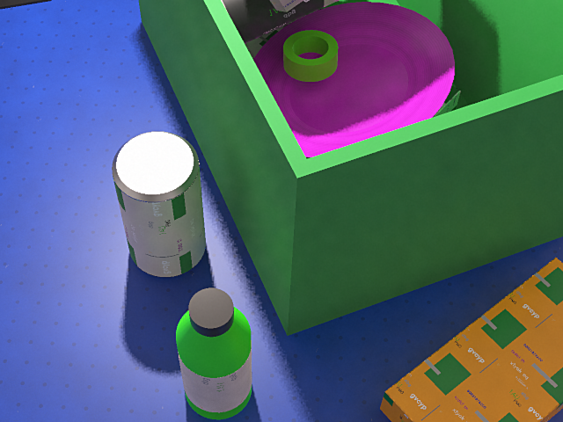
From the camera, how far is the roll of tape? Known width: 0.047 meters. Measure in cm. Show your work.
Physical size ≈ 4.7 cm (as stated)
Opposite edges: (283, 55), (337, 55)
Apparent size = 337 − 283 = 54 px
Focal length ≈ 930 px
Distance = focal length × physical size ÷ apparent size = 930 × 4.7 ÷ 54 = 80.9 cm
